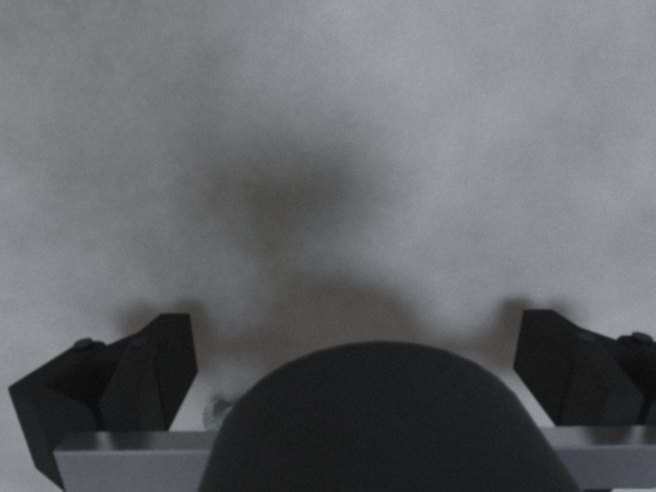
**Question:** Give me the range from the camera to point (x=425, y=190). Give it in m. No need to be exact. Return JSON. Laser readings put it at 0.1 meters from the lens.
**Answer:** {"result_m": 0.1}

